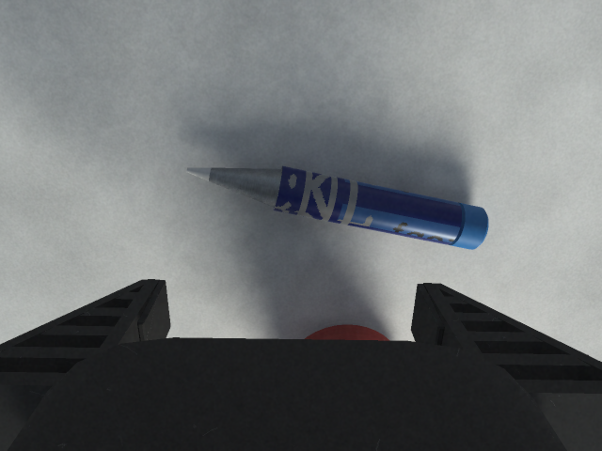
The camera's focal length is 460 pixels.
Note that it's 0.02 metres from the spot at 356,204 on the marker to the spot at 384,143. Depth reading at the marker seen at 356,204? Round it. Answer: 0.12 metres
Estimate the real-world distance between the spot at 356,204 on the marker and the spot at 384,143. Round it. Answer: 0.02 metres
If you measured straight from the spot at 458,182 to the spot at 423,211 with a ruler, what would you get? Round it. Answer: 0.02 metres
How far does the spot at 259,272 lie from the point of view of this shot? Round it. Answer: 0.14 metres
